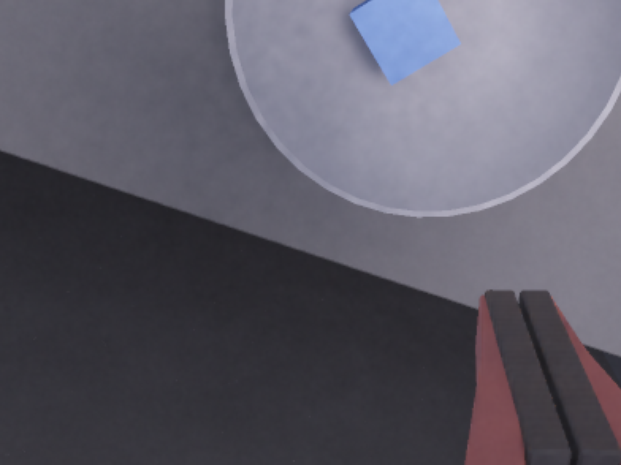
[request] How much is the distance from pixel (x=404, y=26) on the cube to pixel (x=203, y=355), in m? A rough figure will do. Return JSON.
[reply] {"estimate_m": 0.28}
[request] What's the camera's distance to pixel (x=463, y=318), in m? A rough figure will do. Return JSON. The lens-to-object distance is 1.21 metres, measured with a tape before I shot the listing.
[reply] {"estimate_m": 1.21}
